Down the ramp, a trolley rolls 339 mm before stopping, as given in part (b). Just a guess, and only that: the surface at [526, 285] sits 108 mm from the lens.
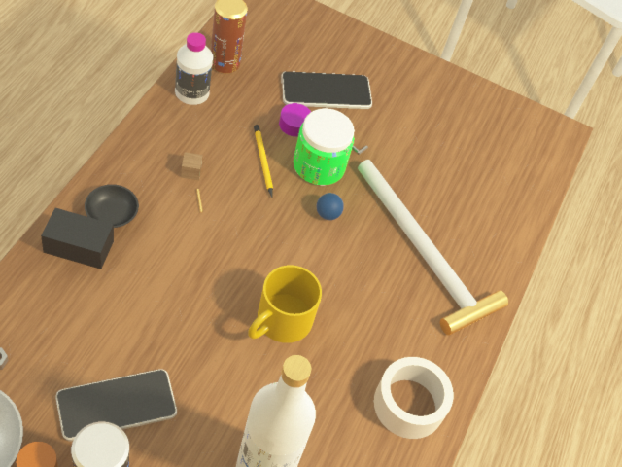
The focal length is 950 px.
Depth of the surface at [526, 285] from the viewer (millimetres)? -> 1476 mm
